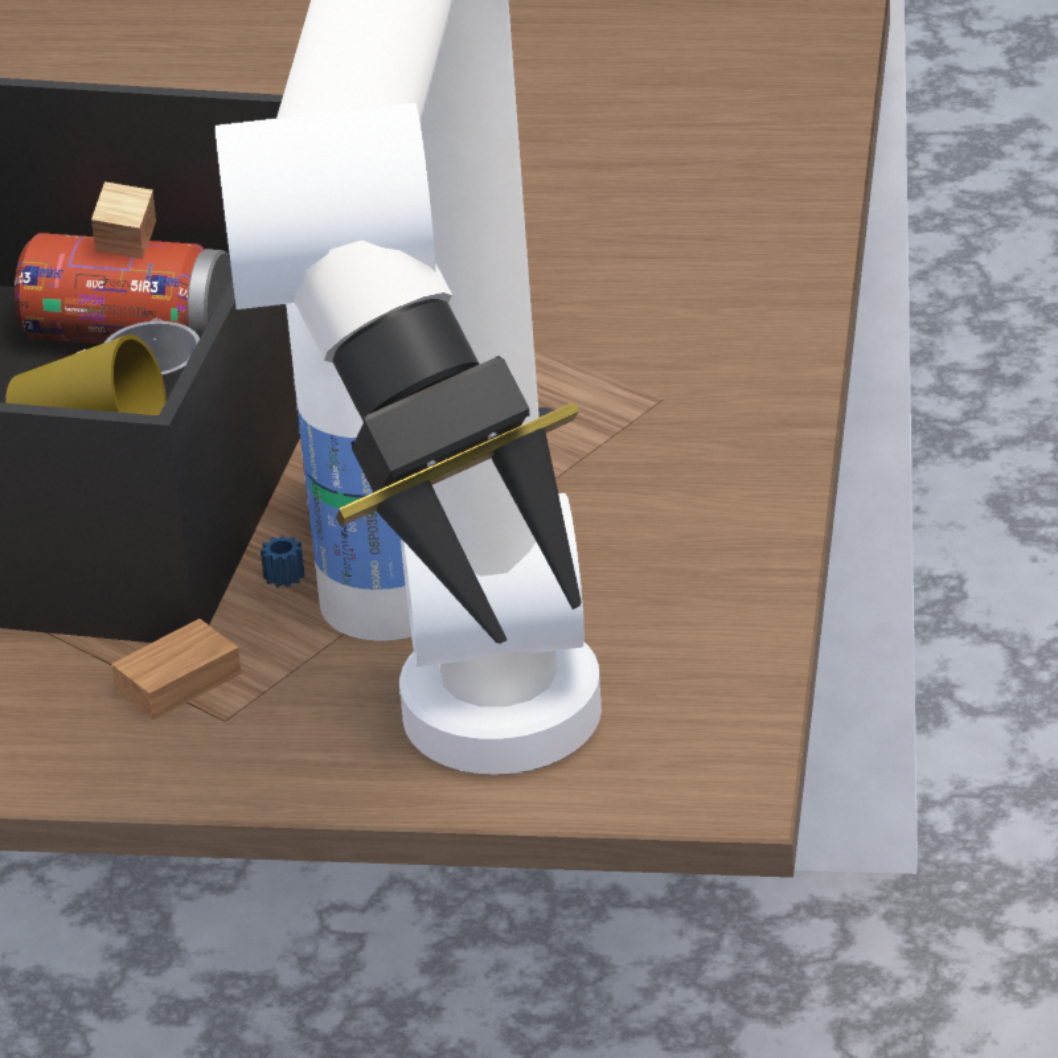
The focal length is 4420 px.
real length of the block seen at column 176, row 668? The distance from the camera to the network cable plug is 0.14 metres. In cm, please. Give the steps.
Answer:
Distance from the camera: about 275.5 cm
Endpoints: (123, 696), (229, 641)
Size in the image = sqrt((229 - 123)^2 + (696 - 641)^2) = 119 px
Physical size = distance from the camera * size in the image / focal length = 275.5 * 119 / 4420 = 7.4 cm
